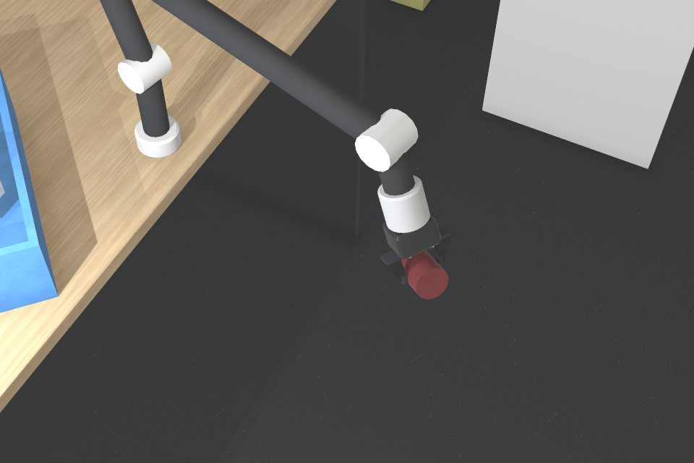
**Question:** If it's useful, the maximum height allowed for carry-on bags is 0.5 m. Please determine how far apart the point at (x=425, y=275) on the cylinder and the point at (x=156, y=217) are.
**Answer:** About 0.46 m

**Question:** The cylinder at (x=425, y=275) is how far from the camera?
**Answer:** About 1.32 m

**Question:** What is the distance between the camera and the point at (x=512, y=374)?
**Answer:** About 2.34 m

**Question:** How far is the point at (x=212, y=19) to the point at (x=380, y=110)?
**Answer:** About 1.64 m

